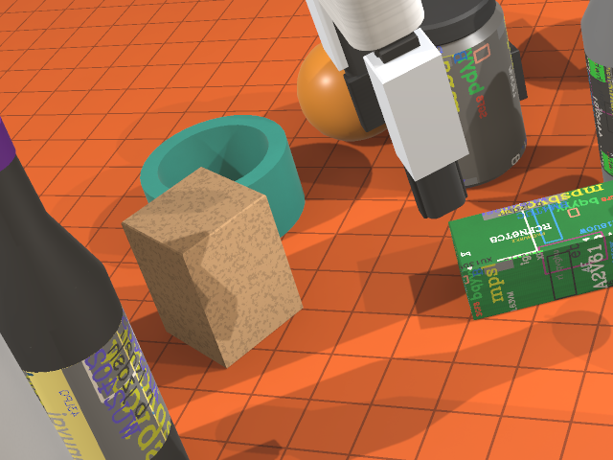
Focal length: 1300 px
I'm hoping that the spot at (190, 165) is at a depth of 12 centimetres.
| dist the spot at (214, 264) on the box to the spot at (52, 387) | 14 centimetres |
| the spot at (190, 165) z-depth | 89 centimetres |
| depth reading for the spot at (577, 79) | 91 centimetres |
